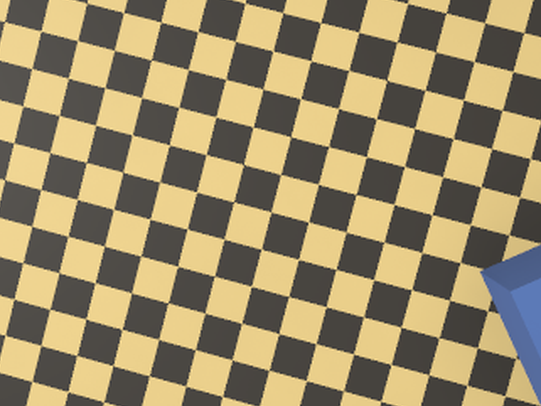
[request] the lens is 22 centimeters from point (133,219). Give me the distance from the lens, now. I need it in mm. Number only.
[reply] 220
